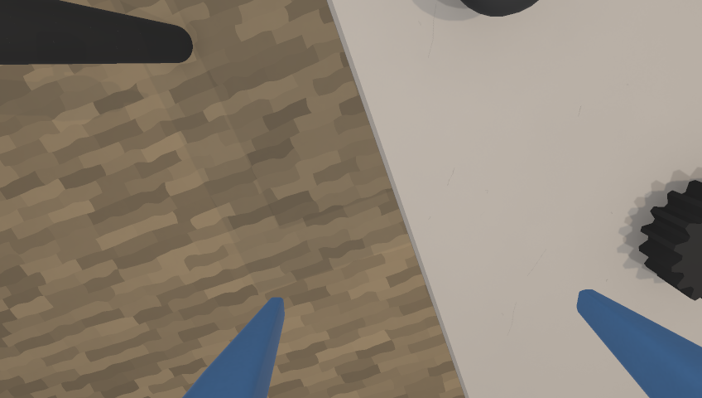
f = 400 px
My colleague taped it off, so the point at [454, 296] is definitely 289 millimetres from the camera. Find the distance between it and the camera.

289 millimetres

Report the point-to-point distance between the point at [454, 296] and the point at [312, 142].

1284 millimetres

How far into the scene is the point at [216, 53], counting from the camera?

1414 millimetres

